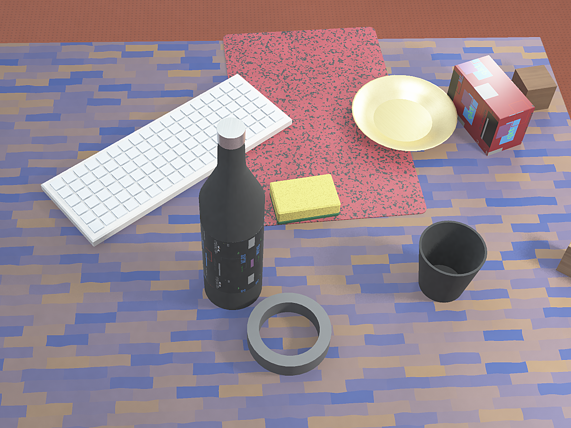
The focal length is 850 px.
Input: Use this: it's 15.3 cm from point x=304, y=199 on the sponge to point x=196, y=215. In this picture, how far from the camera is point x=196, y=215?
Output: approximately 118.8 cm
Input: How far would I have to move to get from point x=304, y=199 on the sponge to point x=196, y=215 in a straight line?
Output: 15.3 cm
